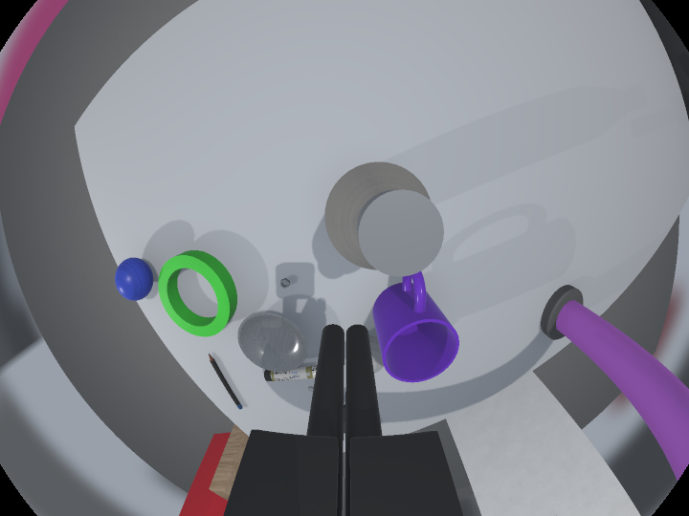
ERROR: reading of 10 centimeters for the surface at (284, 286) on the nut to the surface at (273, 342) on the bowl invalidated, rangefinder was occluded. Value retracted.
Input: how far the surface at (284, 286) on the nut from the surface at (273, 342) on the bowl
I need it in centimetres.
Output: 8
